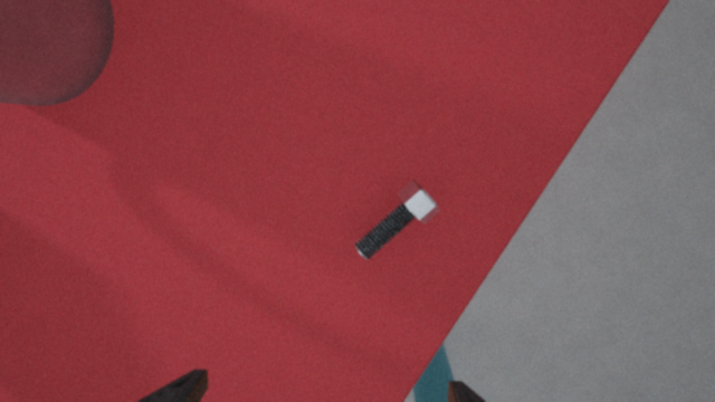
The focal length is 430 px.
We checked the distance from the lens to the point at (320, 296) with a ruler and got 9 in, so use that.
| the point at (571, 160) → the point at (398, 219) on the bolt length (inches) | 35 |
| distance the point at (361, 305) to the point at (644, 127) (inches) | 38 |
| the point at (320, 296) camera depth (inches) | 9 |
